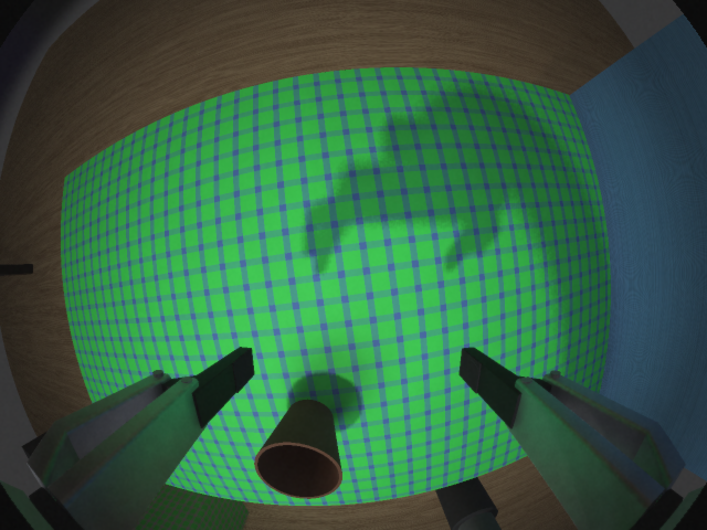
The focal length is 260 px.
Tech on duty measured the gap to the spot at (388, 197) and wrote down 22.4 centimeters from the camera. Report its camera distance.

22.4 centimeters

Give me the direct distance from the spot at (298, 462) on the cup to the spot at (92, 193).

~41.6 centimeters

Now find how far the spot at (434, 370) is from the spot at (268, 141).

~27.3 centimeters

